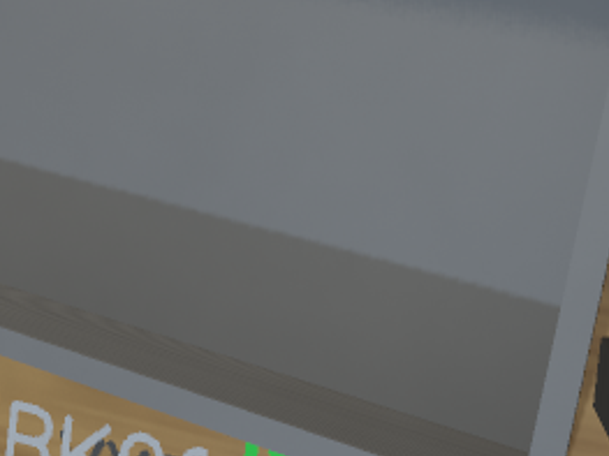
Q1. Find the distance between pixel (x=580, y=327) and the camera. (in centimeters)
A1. 18.4 centimeters.

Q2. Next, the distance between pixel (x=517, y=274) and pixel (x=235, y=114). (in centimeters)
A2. 7.9 centimeters.

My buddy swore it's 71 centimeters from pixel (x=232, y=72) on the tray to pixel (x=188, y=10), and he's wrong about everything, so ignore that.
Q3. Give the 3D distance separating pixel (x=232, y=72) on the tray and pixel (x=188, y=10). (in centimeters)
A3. 2.1 centimeters.

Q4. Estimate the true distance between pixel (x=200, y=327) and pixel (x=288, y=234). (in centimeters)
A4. 3.4 centimeters.

